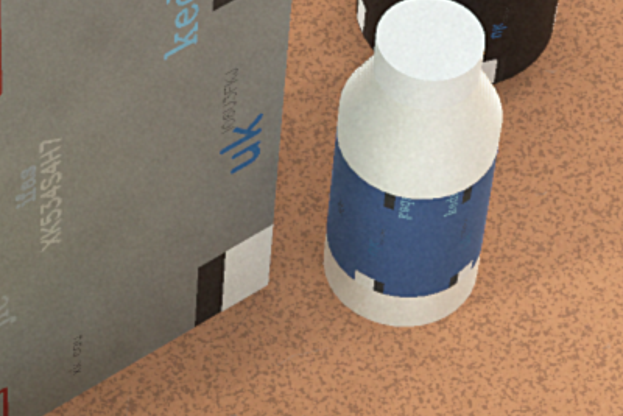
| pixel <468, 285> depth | 106 cm. |
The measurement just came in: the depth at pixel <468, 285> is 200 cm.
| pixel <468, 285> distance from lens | 200 cm. |
